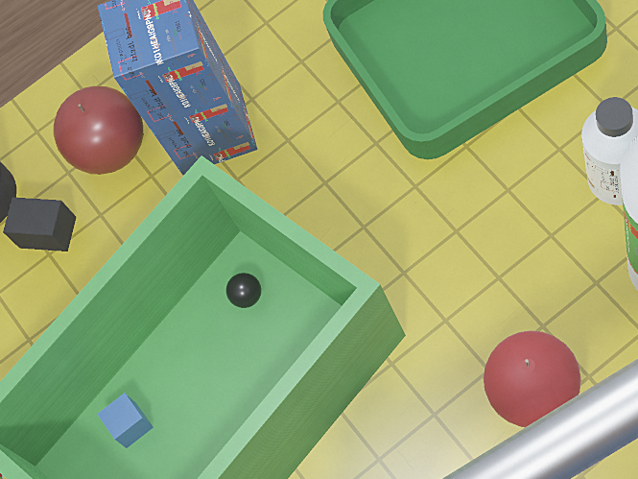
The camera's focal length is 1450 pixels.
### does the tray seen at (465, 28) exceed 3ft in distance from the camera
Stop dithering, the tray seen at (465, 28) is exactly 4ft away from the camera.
Yes

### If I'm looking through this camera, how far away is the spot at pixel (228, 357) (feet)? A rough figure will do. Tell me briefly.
The depth is 4ft.

